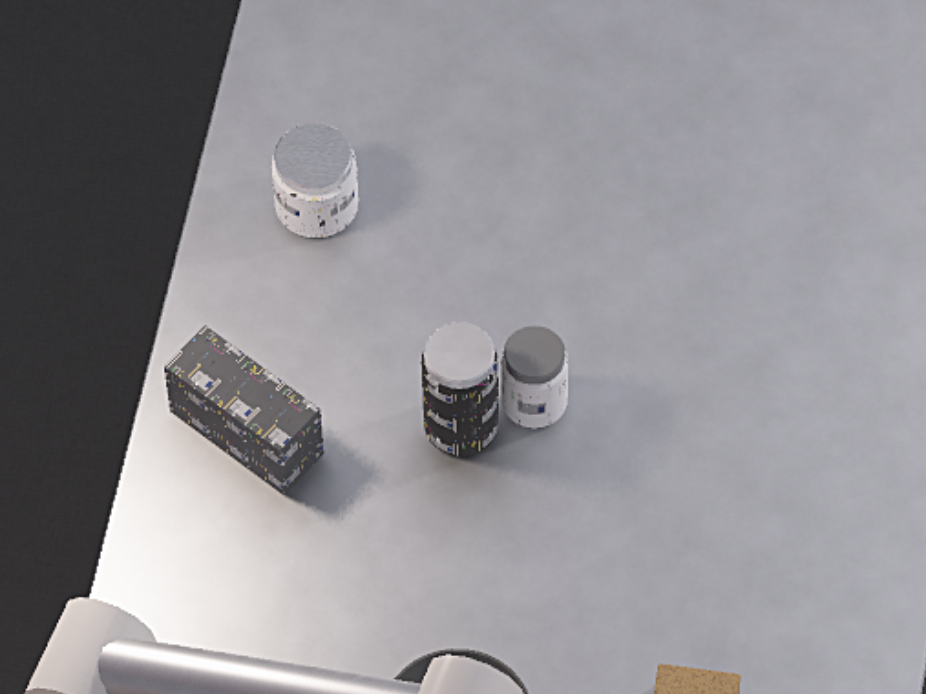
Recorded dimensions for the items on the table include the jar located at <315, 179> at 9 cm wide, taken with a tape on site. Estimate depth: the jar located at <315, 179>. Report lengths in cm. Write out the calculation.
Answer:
Physical span = 9.0 cm (from the question)
Edge pixels: (273, 179), (357, 179)
Span in the image = 357 - 273 = 84 px
Focal length ≈ 5040 px
Distance from the camera = focal length · physical span / span in the image = 5040 · 9.0 / 84 = 540.0 cm
